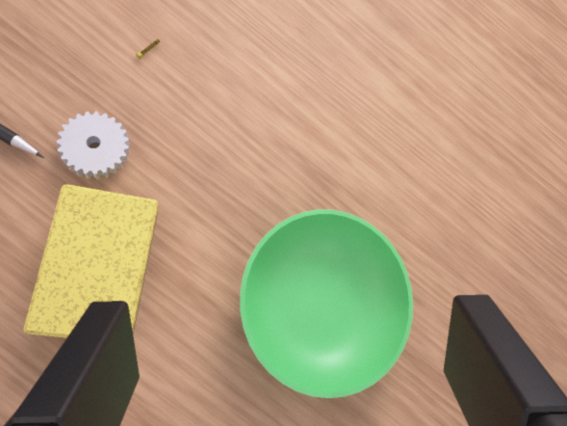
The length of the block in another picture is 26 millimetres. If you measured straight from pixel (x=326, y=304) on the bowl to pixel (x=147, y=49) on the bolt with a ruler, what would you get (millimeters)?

~222 millimeters

